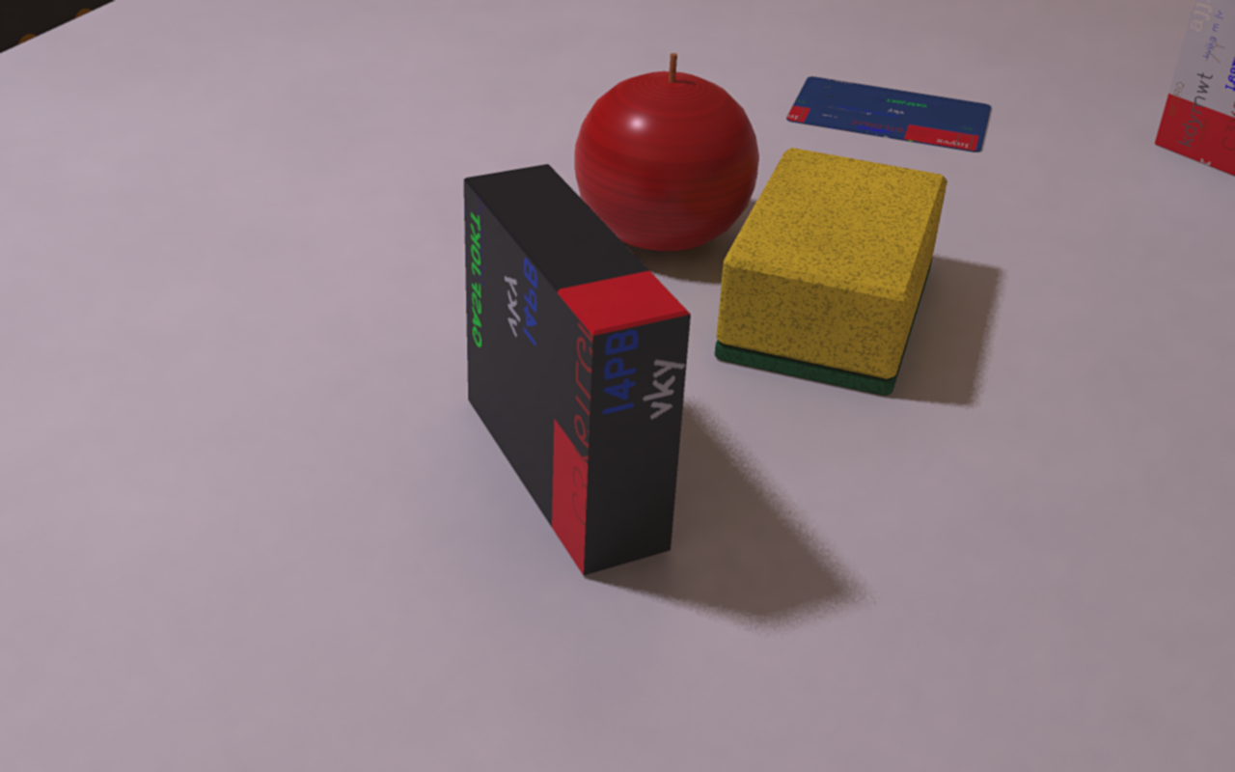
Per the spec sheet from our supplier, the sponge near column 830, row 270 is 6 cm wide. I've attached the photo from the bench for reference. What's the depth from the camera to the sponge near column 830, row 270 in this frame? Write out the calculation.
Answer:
Physical size = 6.0 cm (given)
Edges: (733, 246), (923, 287)
Size in the image = √((923 - 733)² + (287 - 246)²) = 194 px
Focal length ≈ 1410 px
Distance = focal length × physical size / size in the image = 1410 × 6.0 / 194 = 43.6 cm
